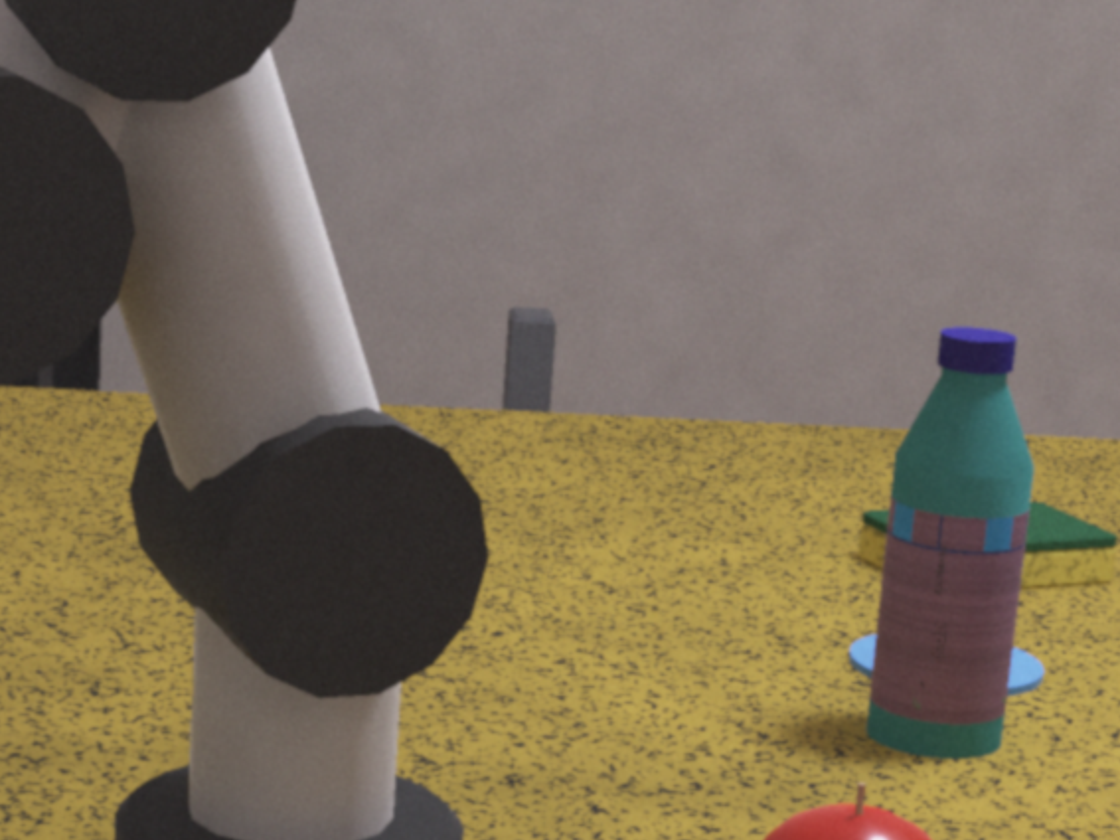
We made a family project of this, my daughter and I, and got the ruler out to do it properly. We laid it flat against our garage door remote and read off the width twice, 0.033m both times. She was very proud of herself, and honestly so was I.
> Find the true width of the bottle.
around 0.054m
